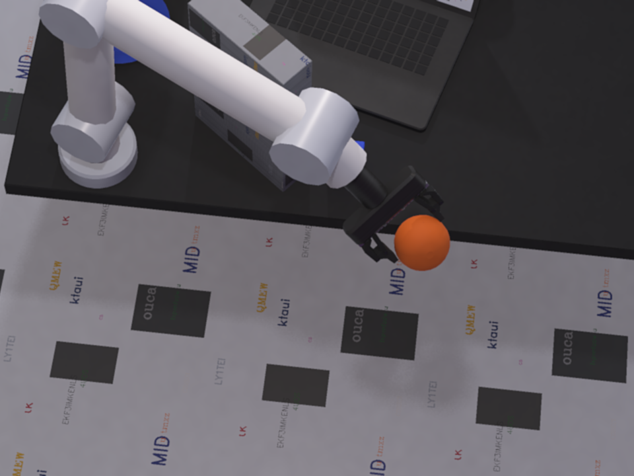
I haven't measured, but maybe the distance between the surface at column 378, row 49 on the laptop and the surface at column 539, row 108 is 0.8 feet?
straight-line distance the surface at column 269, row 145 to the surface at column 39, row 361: 3.1 feet
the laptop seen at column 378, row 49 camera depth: 10.1 feet
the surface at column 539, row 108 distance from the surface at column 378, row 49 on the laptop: 0.9 feet
